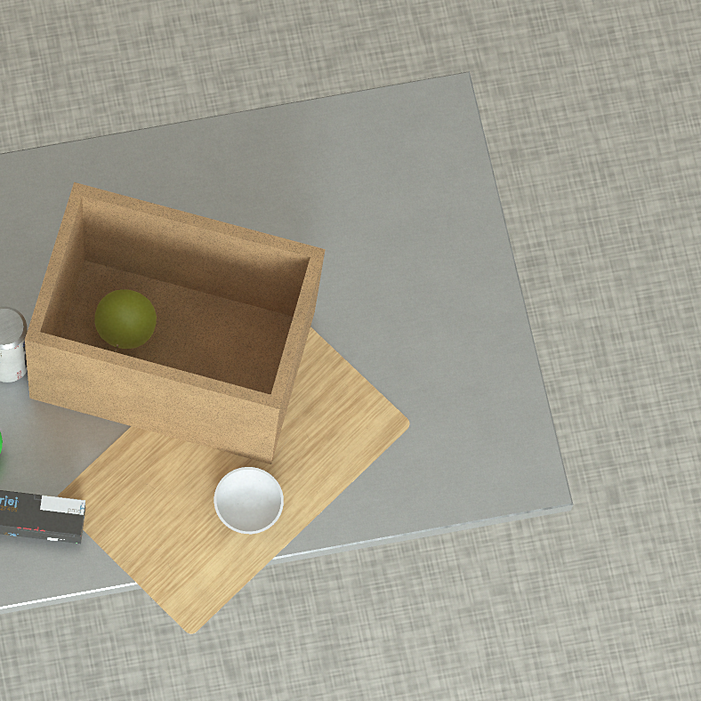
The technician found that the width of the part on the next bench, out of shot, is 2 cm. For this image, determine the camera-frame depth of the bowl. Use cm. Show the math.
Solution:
True size ≈ 8.1 cm
Opposite edges: (214, 500), (283, 500)
Size in the image = 283 - 214 = 69 px
Focal length ≈ 3350 px
Depth = focal length · true size / size in the image = 3350 · 8.1 / 69 = 393.3 cm
